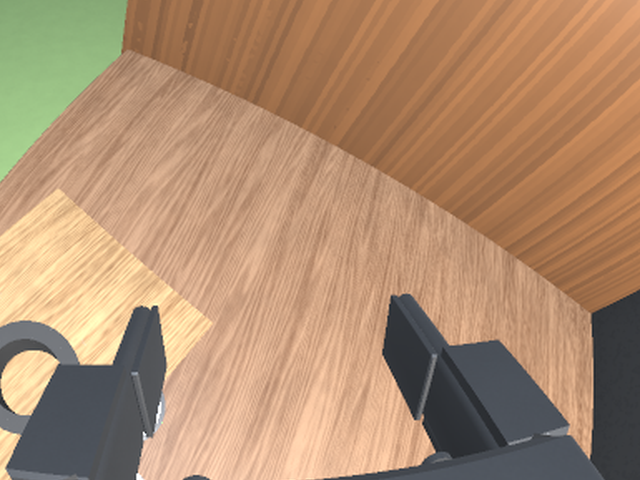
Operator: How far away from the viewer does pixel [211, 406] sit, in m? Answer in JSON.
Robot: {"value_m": 0.428}
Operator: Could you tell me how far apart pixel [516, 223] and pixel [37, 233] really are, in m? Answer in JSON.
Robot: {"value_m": 0.764}
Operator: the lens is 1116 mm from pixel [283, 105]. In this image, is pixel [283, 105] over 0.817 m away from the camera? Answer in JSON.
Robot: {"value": true}
